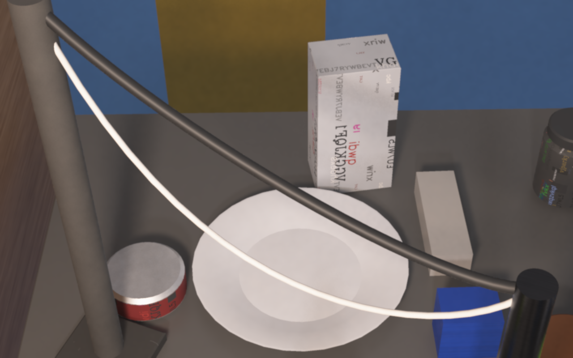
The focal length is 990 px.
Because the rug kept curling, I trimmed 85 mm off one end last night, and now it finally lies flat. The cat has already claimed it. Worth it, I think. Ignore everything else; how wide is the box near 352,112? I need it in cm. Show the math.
Depth ≈ 109.0 cm
Edges: (308, 113), (396, 113)
Size in pixels = 396 − 308 = 88 px
Physical size = depth × size in pixels / focal length = 109.0 × 88 / 990 = 9.7 cm
